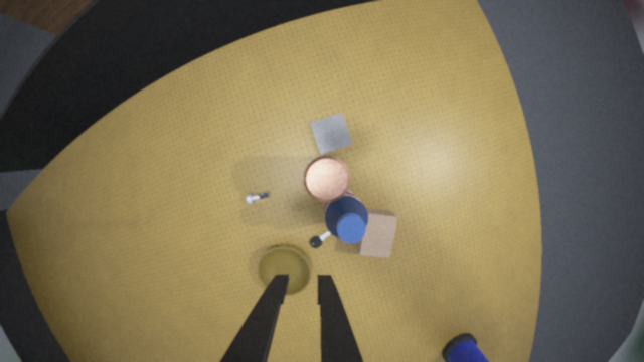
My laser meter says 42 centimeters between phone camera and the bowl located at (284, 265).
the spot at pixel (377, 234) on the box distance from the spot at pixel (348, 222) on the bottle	13 centimeters.
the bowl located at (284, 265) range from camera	42 centimeters.
